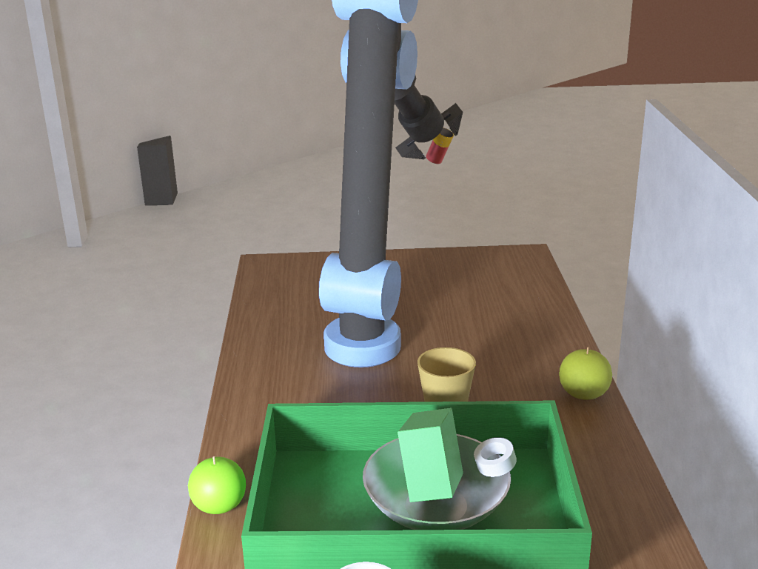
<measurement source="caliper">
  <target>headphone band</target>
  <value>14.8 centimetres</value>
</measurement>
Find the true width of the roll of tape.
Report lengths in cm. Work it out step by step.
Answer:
Distance from the camera: about 117.1 cm
Endpoints: (477, 463), (514, 450)
Size in the image = sqrt((514 - 477)^2 + (463 - 450)^2) = 39 px
Focal length: about 960 px
Physical size = distance from the camera * size in the image / focal length = 117.1 * 39 / 960 = 4.8 cm
